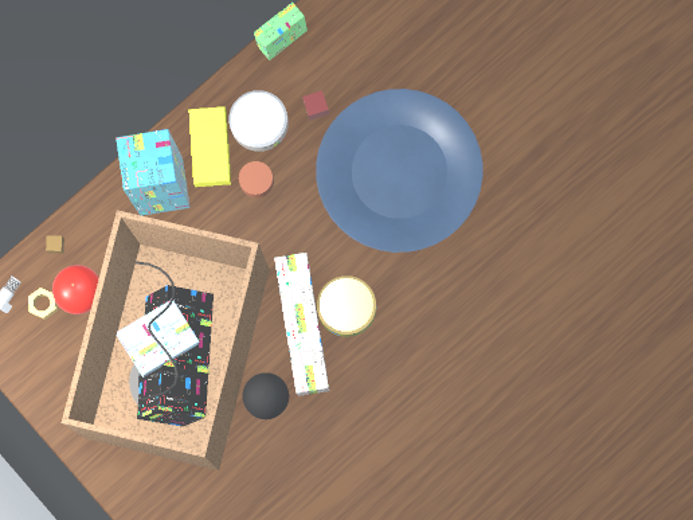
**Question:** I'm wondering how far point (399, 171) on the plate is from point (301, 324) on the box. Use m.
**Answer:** It's about 0.27 m.

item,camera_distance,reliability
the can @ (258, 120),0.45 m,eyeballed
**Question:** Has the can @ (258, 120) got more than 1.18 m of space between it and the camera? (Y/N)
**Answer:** Y

